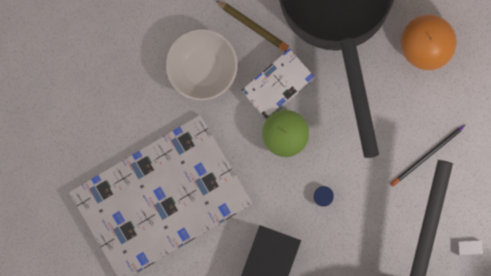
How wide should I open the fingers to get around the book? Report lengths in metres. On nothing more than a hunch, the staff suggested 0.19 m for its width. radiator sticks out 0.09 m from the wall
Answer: About 0.15 m
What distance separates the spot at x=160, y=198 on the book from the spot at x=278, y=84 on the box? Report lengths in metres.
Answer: About 0.24 m
